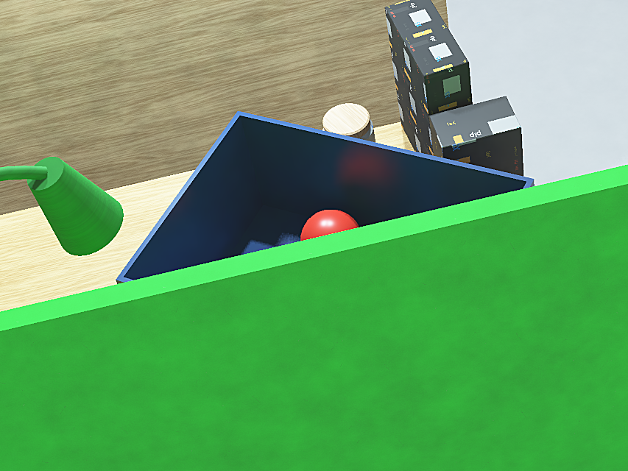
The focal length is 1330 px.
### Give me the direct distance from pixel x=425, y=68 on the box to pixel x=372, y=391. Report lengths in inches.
23.6 inches

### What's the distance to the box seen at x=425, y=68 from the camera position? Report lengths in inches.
64.4 inches

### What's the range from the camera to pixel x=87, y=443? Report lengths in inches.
44.7 inches

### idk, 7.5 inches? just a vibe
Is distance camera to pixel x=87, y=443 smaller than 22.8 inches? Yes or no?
No

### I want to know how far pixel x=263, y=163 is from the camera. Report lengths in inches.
68.8 inches

